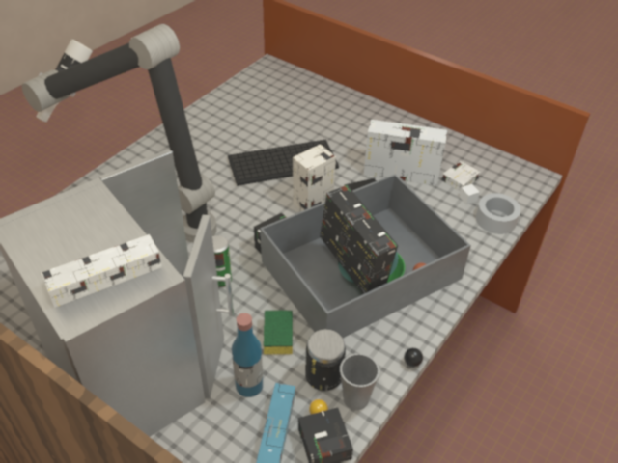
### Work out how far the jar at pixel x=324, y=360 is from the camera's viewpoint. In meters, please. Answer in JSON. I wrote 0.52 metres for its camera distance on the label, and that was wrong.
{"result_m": 1.39}

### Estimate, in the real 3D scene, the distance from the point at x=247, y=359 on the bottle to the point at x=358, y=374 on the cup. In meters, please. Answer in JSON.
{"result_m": 0.25}

